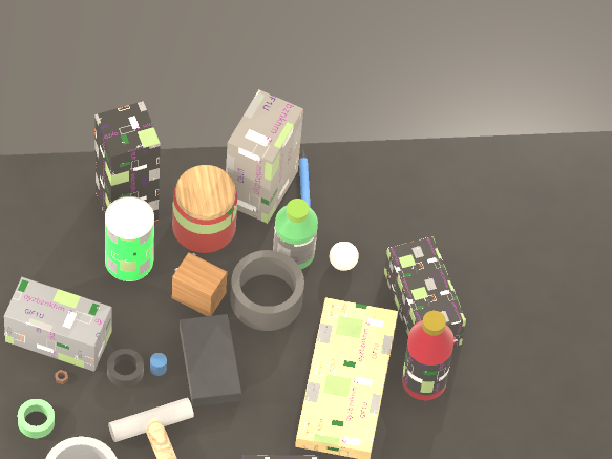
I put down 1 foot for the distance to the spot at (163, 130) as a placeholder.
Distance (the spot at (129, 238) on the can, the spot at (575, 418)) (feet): 2.1
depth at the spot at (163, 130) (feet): 19
